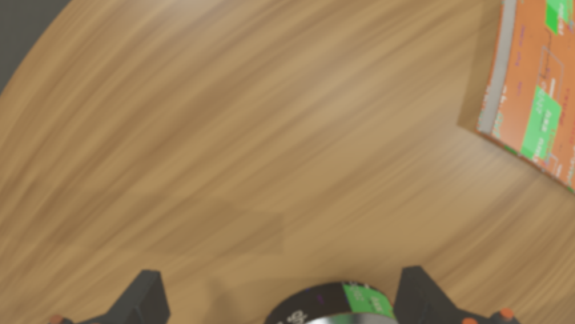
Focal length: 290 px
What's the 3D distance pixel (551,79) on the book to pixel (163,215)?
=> 23 centimeters
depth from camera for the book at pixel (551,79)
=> 12 centimeters
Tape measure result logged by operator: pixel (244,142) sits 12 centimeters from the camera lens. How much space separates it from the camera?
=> 12 centimeters
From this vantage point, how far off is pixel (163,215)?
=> 12 centimeters
